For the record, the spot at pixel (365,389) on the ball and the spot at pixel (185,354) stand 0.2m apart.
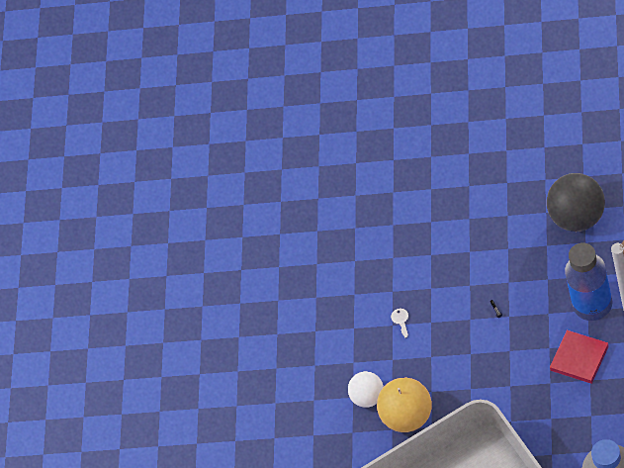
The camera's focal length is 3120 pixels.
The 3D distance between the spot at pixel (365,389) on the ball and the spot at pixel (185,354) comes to 0.2m.
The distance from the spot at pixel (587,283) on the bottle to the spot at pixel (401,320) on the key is 0.2m.
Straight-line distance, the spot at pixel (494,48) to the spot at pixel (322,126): 0.2m.
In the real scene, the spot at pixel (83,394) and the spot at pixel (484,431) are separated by 0.4m, point to point.
